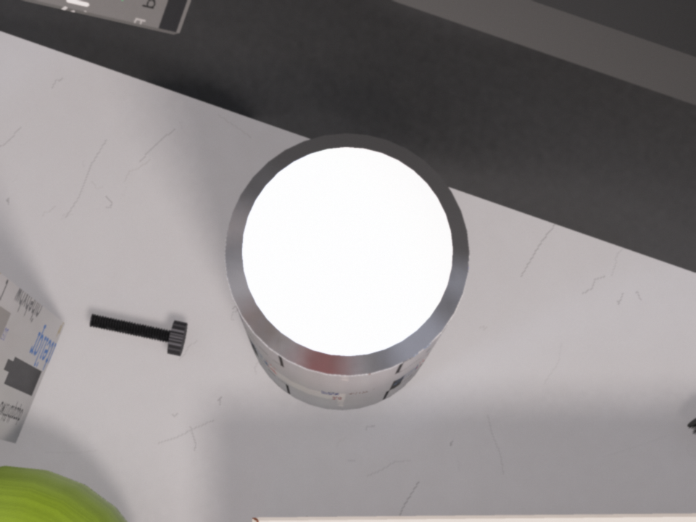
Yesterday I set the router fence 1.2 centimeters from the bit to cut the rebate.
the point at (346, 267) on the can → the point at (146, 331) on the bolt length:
13.9 centimeters
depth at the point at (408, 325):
41.3 centimeters
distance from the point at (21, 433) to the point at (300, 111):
12 centimeters
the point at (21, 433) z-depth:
54.2 centimeters
